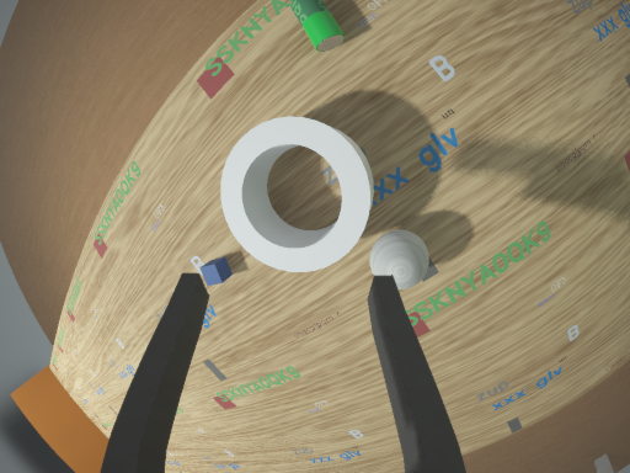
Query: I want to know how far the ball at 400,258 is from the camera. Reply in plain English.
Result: The depth of the ball at 400,258 is 0.193 metres.
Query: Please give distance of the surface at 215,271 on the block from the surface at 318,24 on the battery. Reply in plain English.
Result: Measured point to point, the surface at 215,271 on the block and the surface at 318,24 on the battery are 0.241 metres apart.
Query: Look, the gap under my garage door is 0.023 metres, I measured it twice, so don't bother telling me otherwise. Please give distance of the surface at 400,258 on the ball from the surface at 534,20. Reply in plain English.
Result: A straight line from the surface at 400,258 on the ball to the surface at 534,20 would be 0.251 metres long.
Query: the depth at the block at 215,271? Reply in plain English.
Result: The block at 215,271 has a depth from the camera of 0.269 metres.
